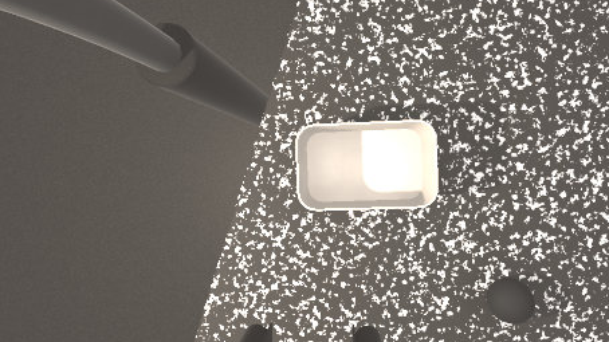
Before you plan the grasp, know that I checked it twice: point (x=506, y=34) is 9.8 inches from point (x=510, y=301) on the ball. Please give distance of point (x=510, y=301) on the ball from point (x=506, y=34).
9.8 inches

